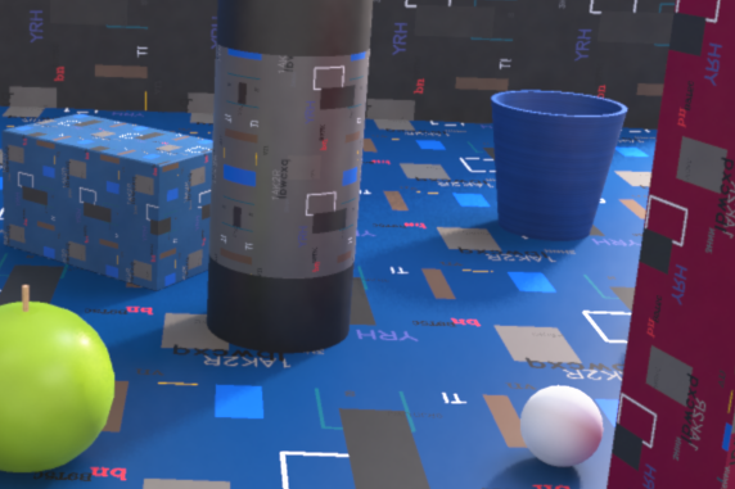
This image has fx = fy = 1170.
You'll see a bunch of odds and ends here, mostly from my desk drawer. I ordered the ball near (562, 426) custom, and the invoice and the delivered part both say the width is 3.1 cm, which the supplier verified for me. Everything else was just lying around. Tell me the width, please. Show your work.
True size = 3.1 cm (as stated)
So the width is 3.1 cm.
